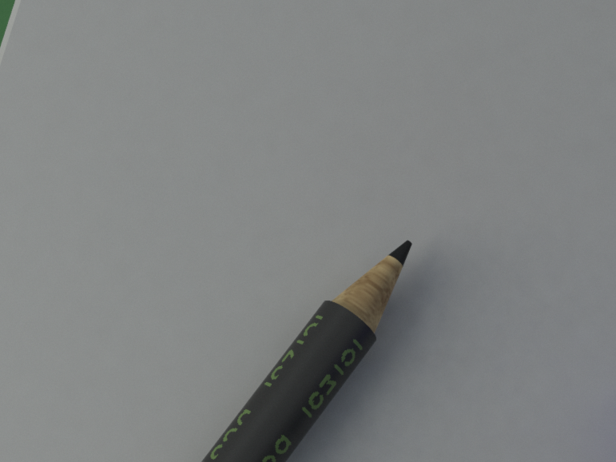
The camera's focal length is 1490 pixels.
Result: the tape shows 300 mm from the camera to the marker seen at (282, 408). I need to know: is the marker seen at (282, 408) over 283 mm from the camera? Yes
